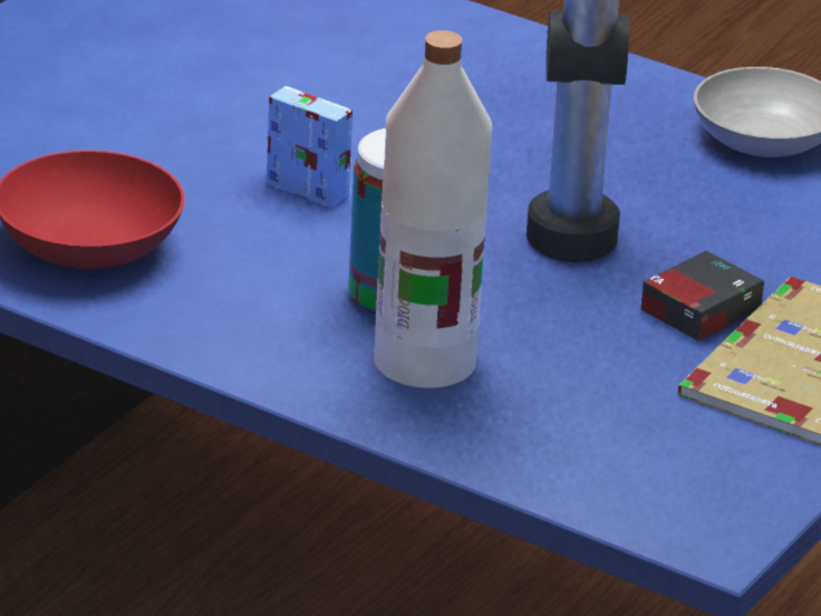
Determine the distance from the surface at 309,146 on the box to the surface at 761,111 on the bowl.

Around 0.47 m.

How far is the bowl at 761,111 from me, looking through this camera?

Around 3.77 m.

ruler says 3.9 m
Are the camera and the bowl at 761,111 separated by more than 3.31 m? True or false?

True.

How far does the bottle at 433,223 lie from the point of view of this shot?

Around 3.38 m.

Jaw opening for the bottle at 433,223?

Around 0.09 m.

